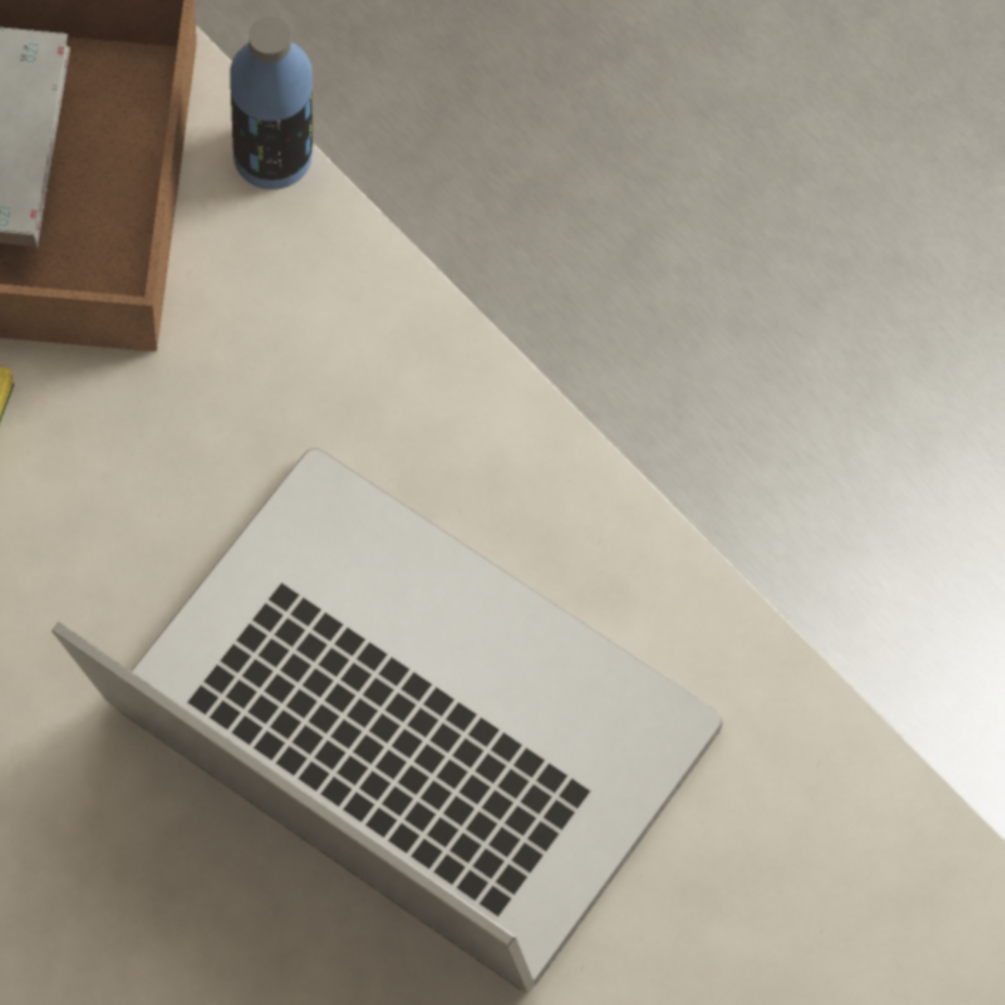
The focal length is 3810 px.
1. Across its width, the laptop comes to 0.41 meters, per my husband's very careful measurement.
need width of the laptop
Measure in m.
0.41m
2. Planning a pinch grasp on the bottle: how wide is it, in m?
0.07m
